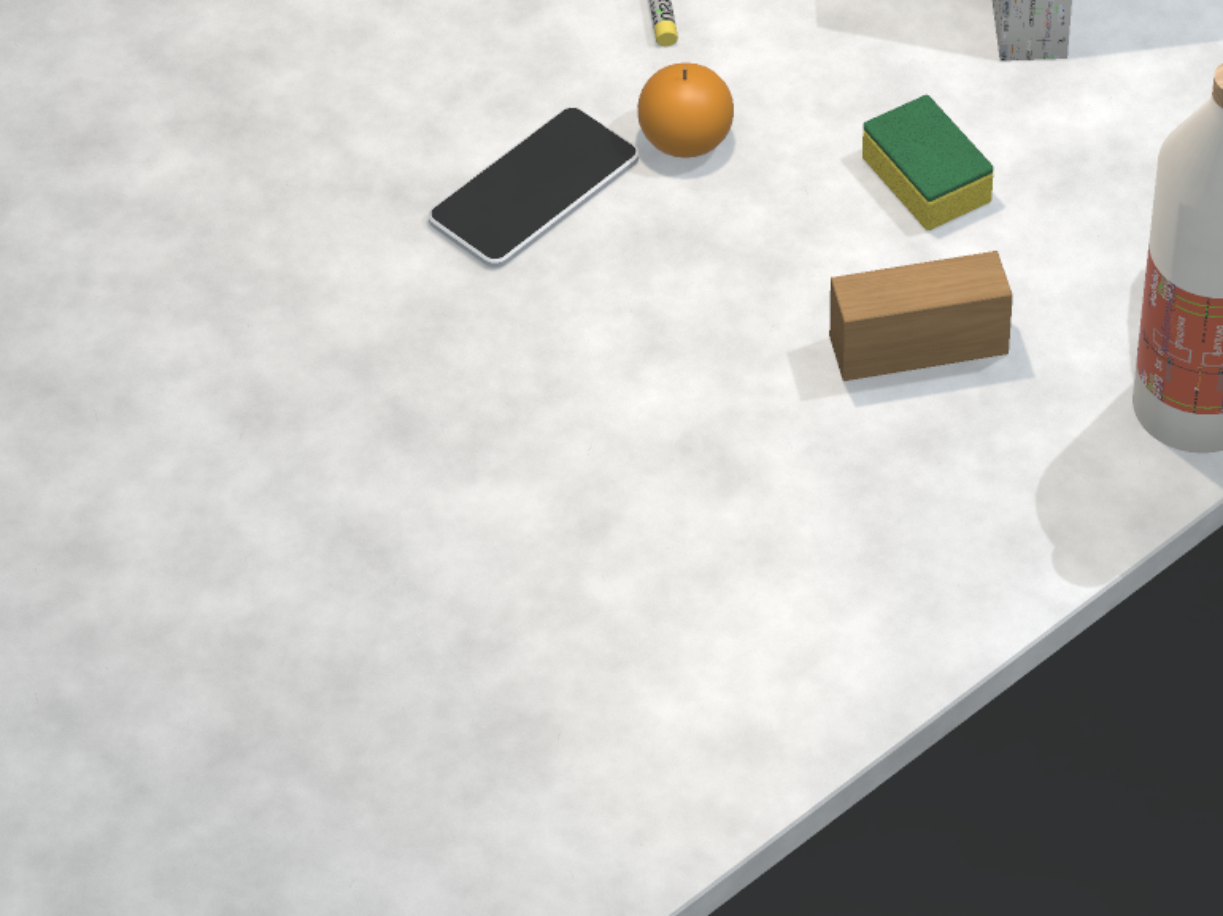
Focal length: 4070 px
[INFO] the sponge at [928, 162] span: 0.09 m.
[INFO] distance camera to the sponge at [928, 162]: 2.83 m.
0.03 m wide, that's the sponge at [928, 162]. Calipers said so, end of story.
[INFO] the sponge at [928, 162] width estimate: 0.03 m.
